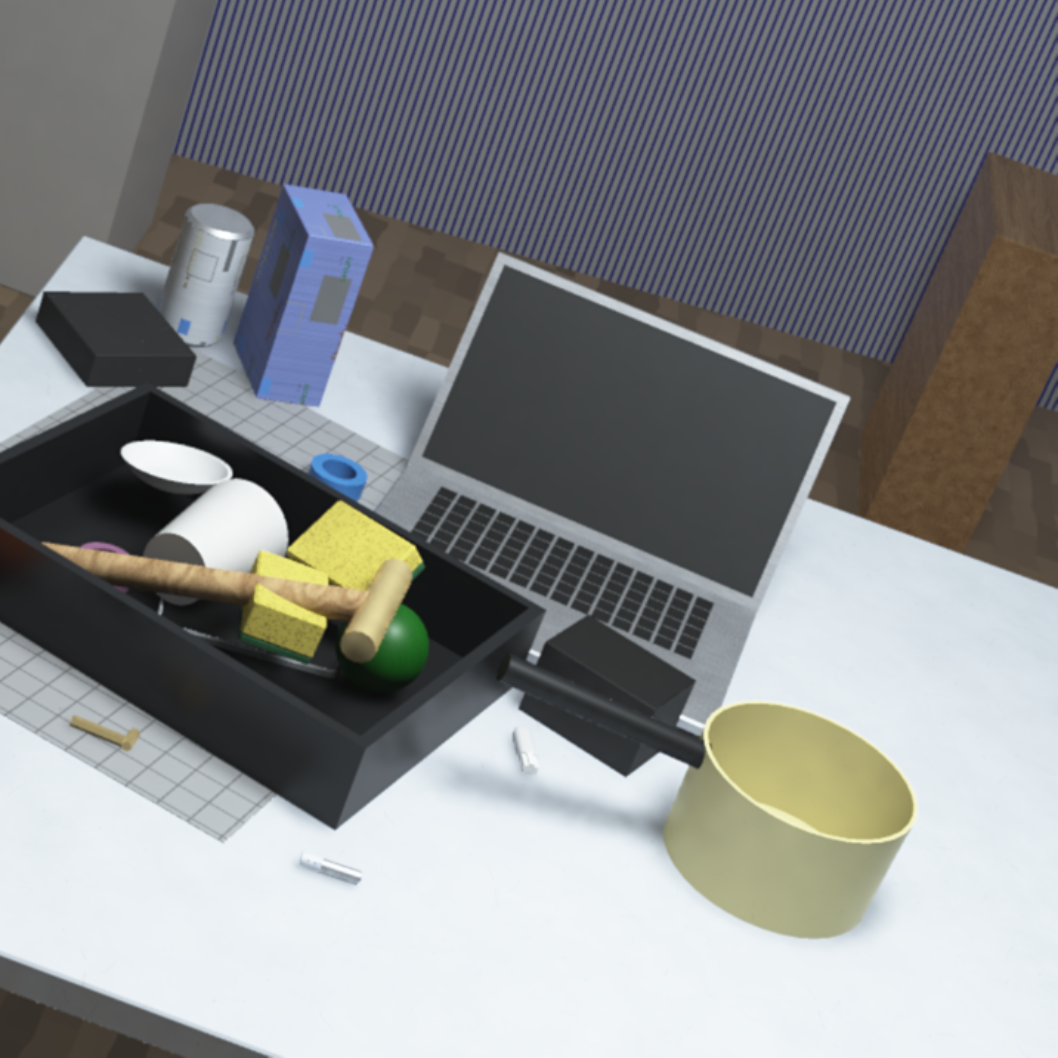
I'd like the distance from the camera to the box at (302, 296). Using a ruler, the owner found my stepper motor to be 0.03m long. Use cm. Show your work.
Physical size ~ 19.9 cm
Opposite edges: (270, 399), (335, 193)
Size in pixels = sqrt((335 - 270)**2 + (399 - 193)**2) = 216 px
Focal length ~ 2690 px
Depth = focal length * physical size / size in pixels = 2690 * 19.9 / 216 = 247.8 cm
